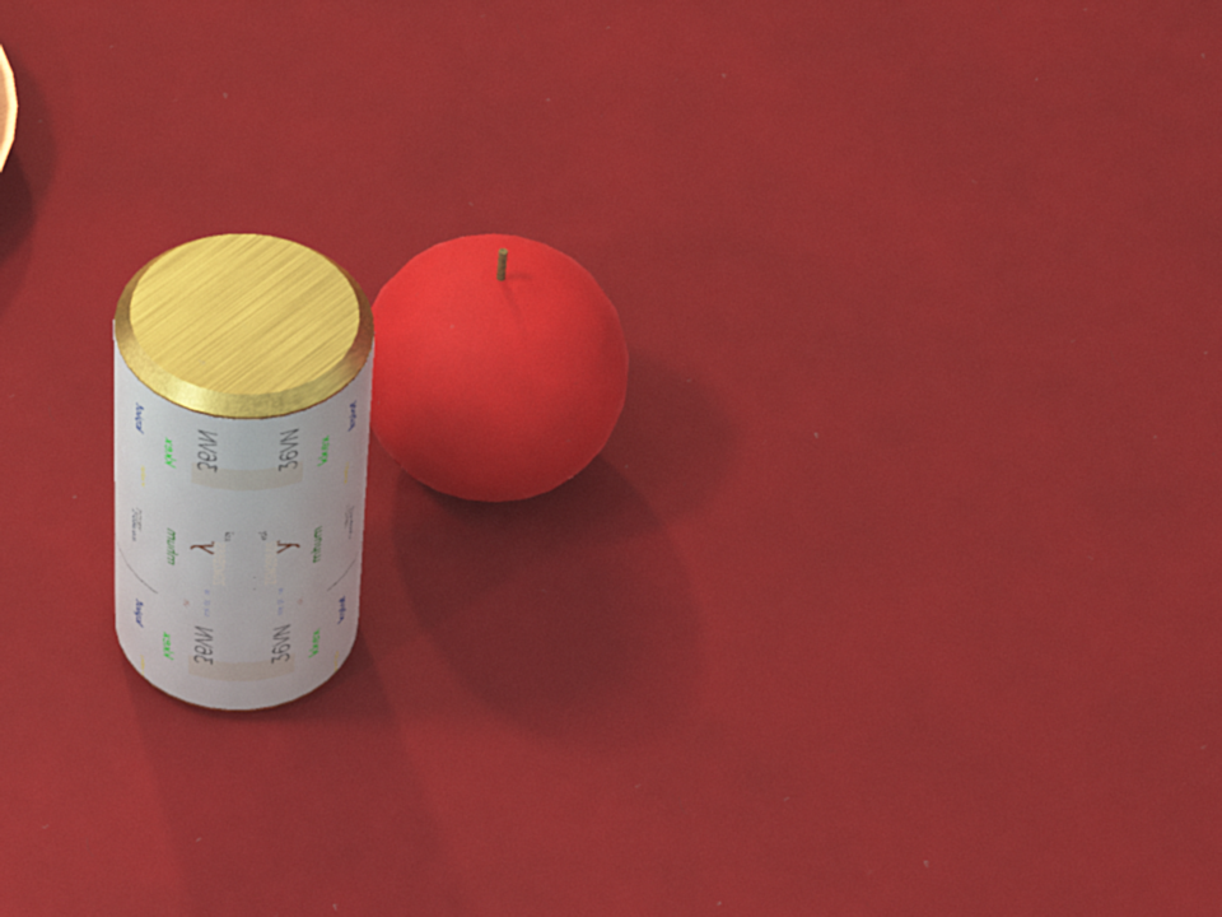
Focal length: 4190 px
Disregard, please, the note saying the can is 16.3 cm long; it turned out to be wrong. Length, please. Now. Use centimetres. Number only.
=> 13.2
